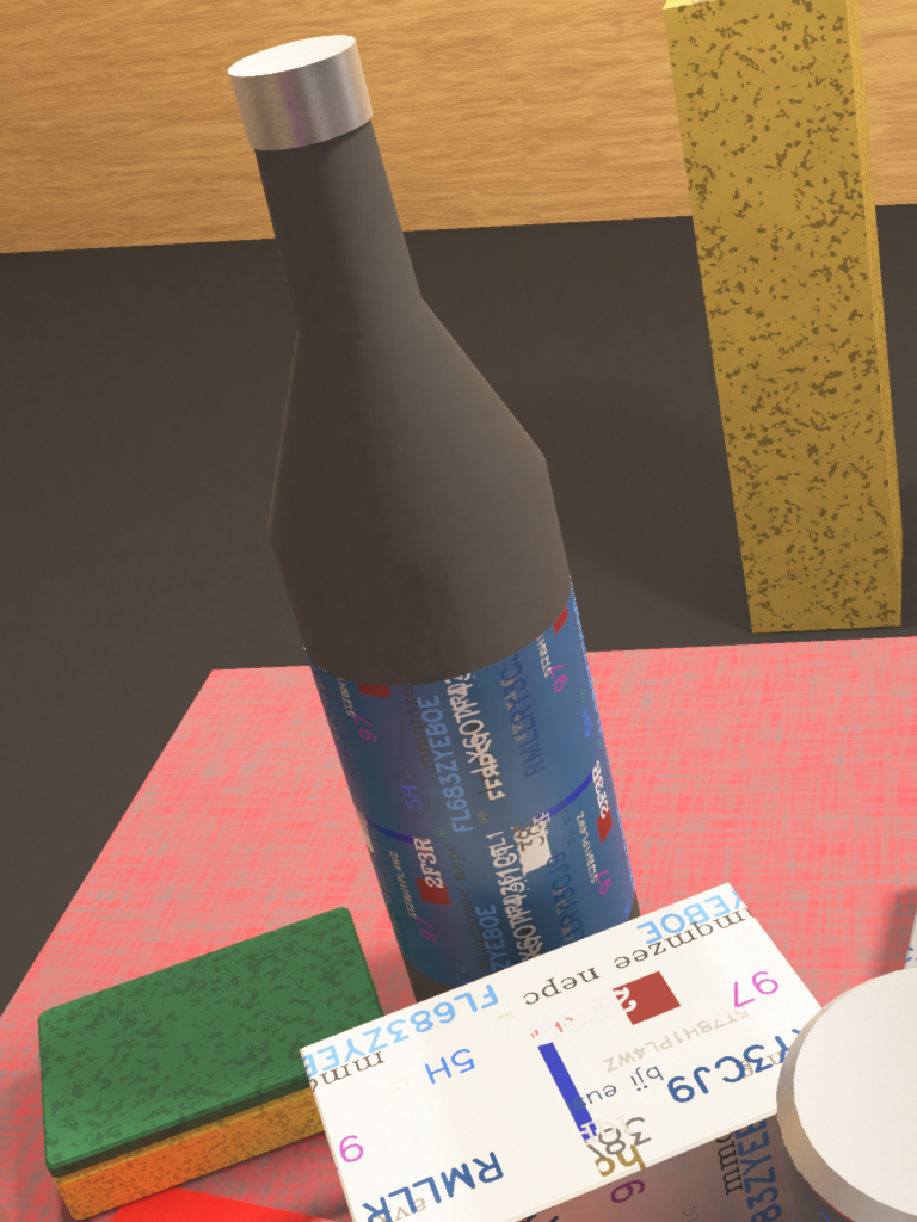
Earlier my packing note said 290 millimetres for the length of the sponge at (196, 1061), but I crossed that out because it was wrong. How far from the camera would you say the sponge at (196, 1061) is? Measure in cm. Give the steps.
True size ≈ 10.7 cm
Edges: (43, 1121), (380, 1003)
Apparent size = √((380 − 43)² + (1121 − 1003)²) = 357 px
Focal length ≈ 1610 px
Depth = focal length × true size ÷ apparent size = 1610 × 10.7 ÷ 357 = 48.3 cm
